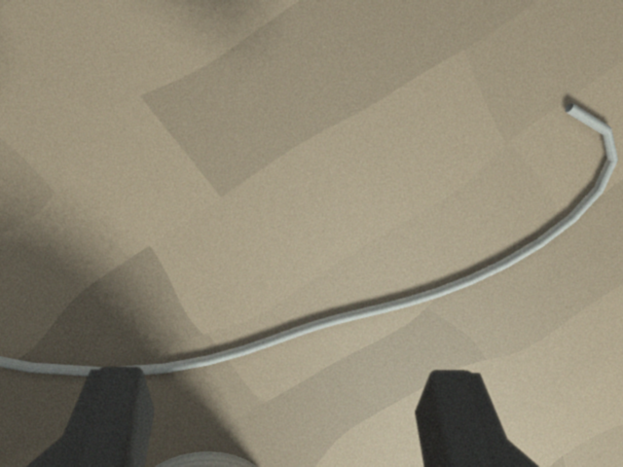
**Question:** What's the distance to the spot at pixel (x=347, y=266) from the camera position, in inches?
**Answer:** 7.9 in

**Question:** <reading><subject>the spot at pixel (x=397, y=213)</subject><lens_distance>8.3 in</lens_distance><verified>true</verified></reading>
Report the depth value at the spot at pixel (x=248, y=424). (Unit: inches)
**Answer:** 9.4 in

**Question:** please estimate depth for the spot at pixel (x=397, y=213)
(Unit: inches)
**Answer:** 8.3 in

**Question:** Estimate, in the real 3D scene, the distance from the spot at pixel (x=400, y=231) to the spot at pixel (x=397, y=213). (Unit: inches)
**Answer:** 0.3 in

